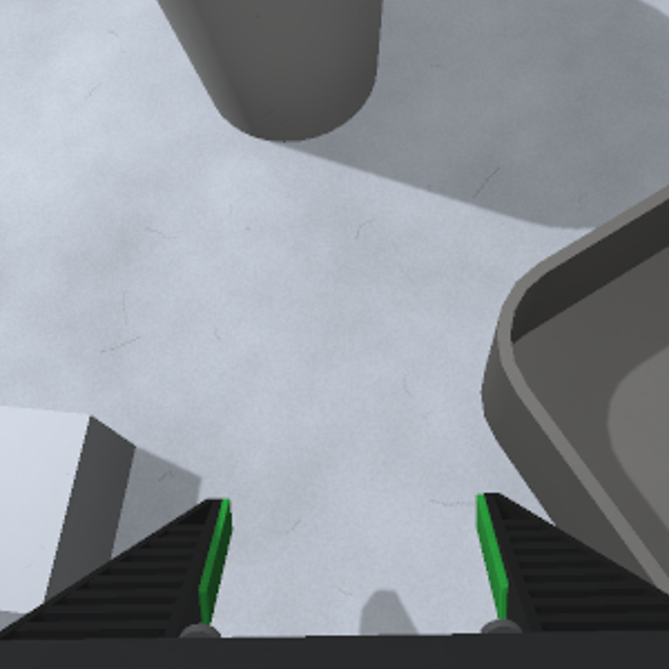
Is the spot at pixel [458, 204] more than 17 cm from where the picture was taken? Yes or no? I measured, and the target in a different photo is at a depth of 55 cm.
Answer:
yes
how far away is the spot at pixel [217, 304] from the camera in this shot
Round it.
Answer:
20 cm
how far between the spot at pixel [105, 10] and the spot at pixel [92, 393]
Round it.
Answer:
12 cm
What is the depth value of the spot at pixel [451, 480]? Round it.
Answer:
18 cm
